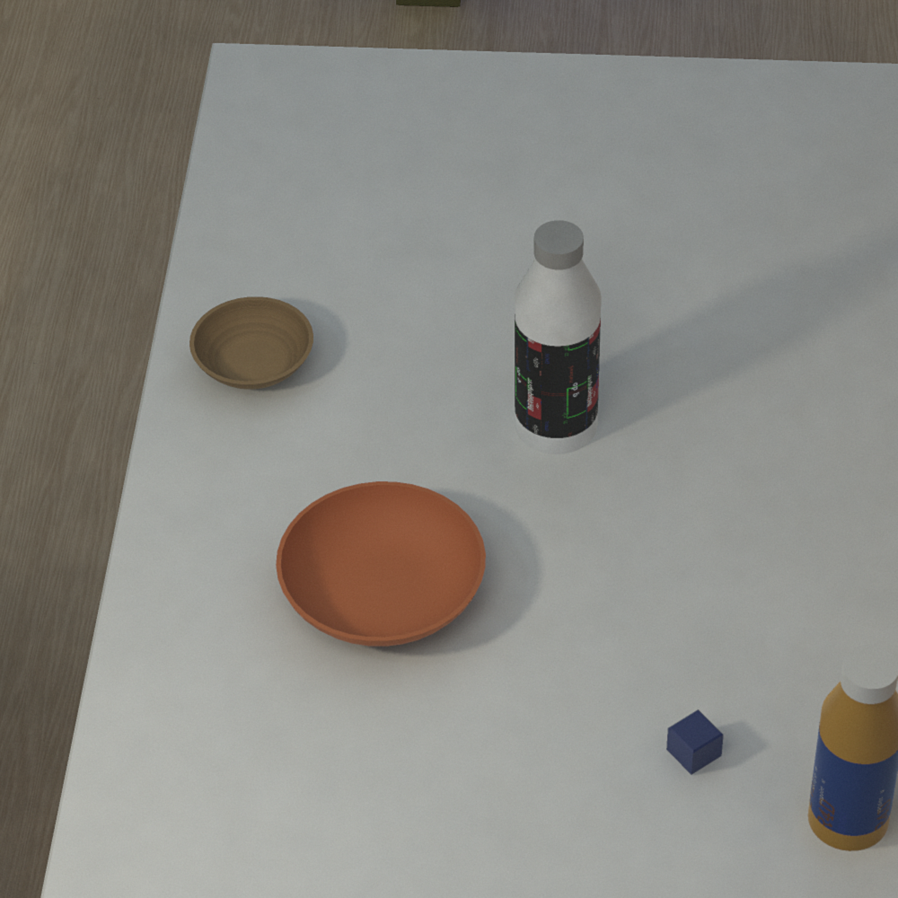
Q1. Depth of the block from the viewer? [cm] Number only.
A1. 160

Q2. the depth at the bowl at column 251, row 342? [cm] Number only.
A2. 185

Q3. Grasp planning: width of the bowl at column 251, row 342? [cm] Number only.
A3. 8

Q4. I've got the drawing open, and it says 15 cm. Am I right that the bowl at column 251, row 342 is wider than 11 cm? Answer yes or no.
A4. yes

